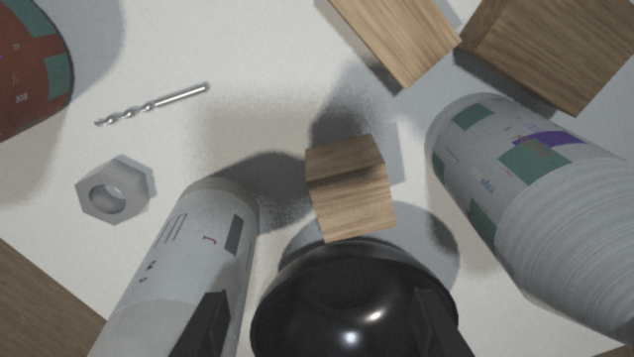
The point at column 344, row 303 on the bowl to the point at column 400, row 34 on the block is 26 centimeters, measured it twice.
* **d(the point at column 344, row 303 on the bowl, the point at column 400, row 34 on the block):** 26 centimeters
